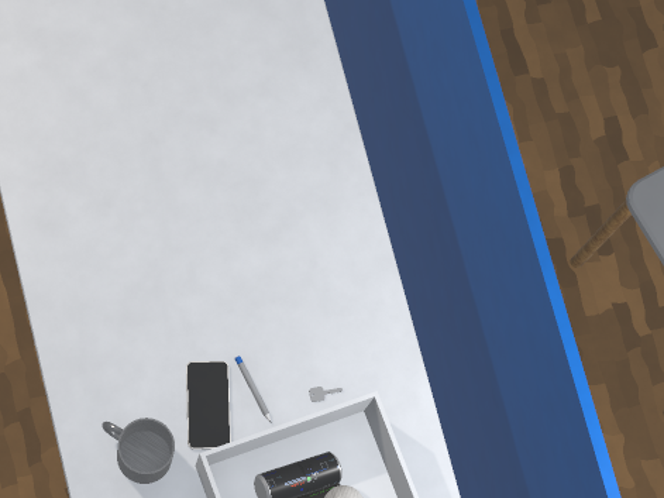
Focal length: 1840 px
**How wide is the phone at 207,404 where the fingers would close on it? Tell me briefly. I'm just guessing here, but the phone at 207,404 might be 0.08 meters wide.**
roughly 0.07 meters

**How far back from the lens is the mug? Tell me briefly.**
The mug sits about 2.99 meters away.

